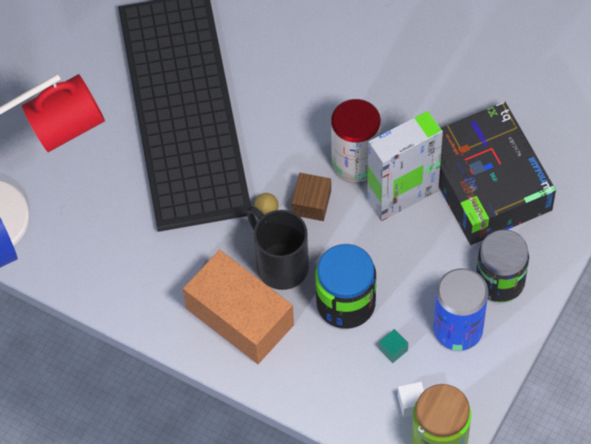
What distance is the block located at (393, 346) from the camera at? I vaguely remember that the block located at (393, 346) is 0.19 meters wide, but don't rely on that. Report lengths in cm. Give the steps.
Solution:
Real span ≈ 3.4 cm
Edges: (384, 355), (402, 336)
Span in pixels = √((402 − 384)² + (355 − 336)²) = 26 px
Focal length ≈ 2200 px
Depth = focal length × real span ÷ span in pixels = 2200 × 3.4 ÷ 26 = 287.7 cm
